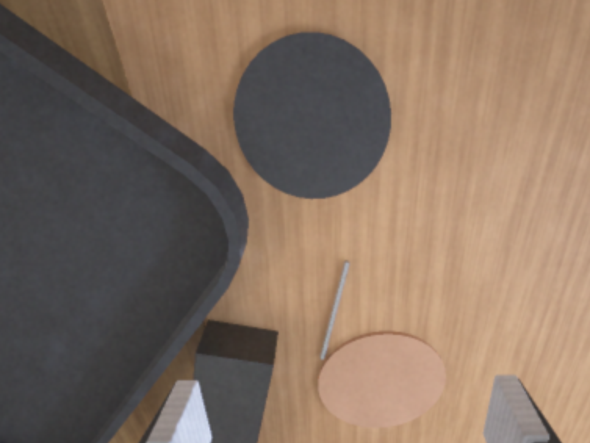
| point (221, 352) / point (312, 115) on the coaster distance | 154 millimeters |
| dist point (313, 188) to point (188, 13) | 103 millimeters |
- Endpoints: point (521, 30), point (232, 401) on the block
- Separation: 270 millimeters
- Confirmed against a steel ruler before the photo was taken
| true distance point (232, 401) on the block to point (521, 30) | 270 millimeters |
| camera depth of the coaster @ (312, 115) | 232 millimeters |
